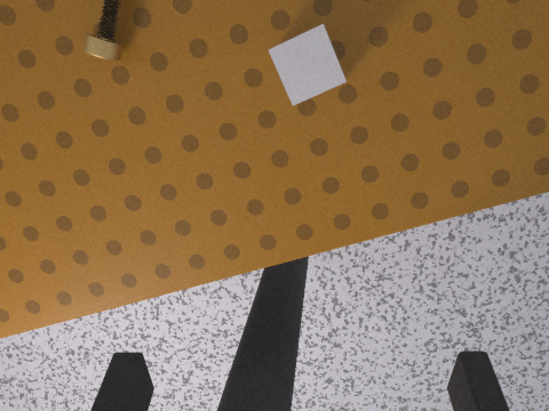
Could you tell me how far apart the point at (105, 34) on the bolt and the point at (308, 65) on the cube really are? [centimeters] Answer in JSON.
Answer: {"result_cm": 17.8}
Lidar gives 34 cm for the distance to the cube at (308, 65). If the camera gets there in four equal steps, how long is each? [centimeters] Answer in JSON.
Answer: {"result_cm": 8.5}
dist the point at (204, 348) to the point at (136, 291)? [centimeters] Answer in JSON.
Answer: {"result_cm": 78.1}
